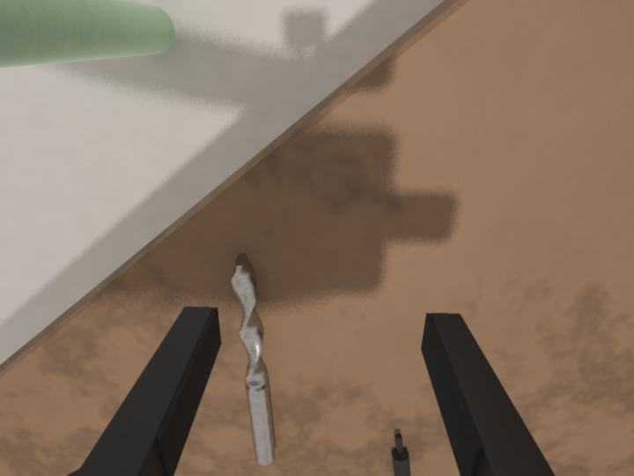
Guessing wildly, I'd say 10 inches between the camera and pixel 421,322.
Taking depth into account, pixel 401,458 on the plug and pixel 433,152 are 6.2 inches apart.
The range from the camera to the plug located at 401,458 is 8.2 inches.
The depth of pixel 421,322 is 7.1 inches.
